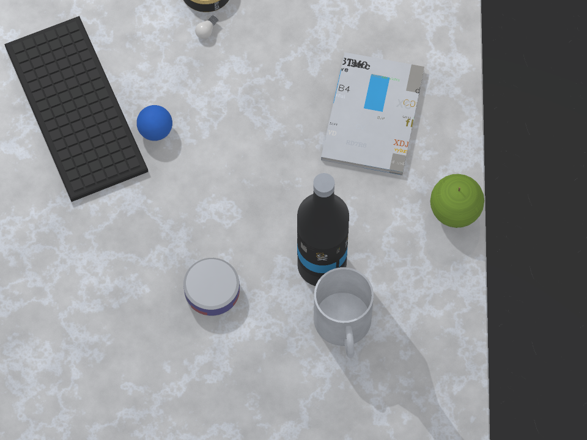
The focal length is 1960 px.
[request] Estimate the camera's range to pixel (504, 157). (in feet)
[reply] 12.4 feet
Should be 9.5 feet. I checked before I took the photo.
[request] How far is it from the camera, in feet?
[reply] 9.5 feet
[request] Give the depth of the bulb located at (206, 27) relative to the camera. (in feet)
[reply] 7.9 feet
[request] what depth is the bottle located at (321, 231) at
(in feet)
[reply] 7.1 feet
